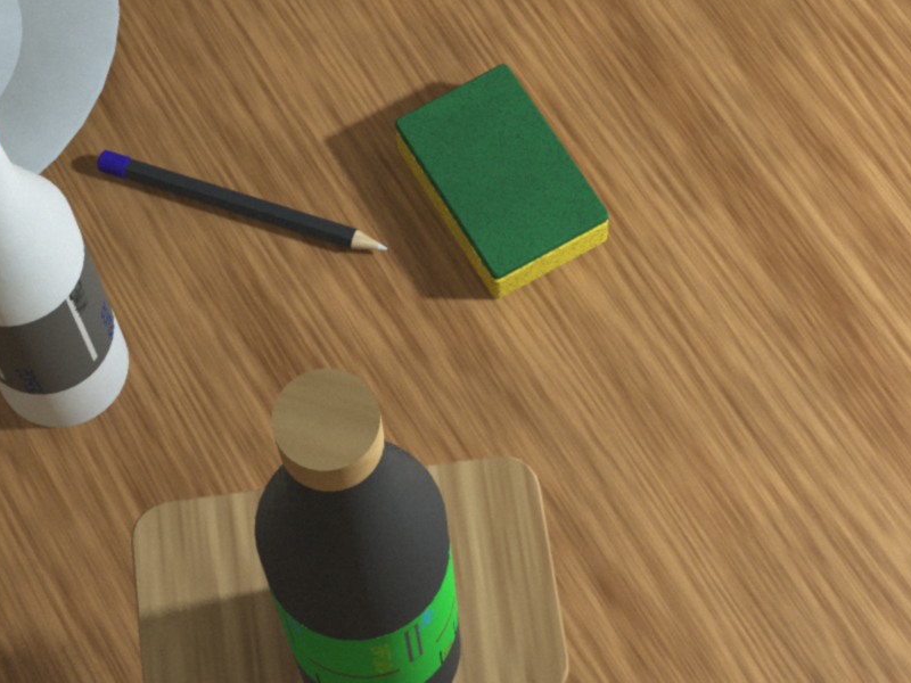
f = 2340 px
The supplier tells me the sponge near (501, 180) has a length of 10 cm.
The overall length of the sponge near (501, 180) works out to 10 cm.
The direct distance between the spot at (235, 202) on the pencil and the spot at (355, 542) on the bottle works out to 43 cm.
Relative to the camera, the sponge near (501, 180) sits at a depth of 110 cm.
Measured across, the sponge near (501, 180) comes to 7 cm.
